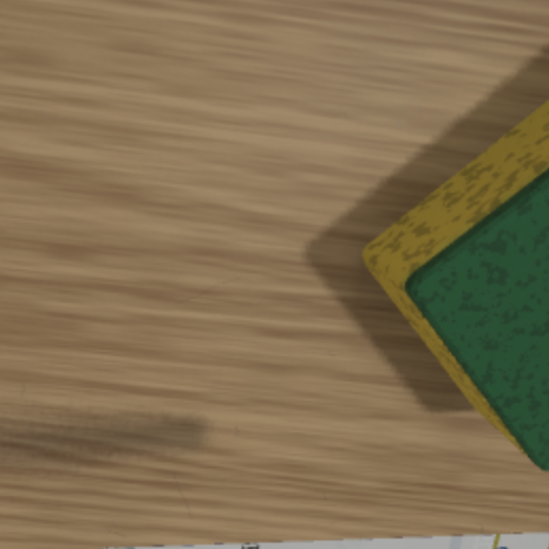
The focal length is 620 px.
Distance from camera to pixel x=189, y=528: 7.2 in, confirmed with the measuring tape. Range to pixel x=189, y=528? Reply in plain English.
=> 7.2 in.
